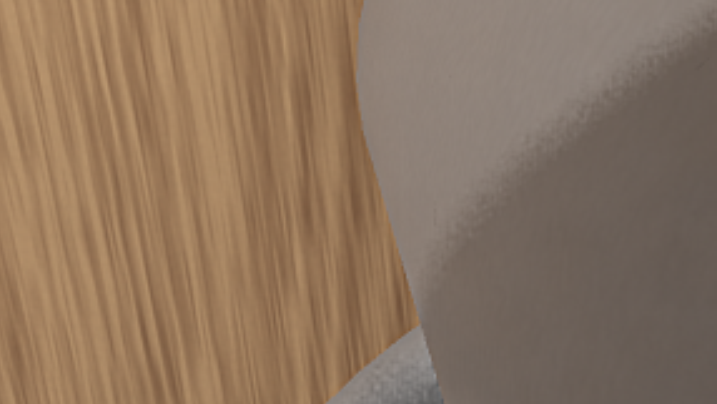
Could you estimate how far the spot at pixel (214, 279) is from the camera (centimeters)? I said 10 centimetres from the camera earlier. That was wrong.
Close to 13 centimetres.
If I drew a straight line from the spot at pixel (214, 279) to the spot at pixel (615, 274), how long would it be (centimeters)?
Straight line: 10 centimetres.
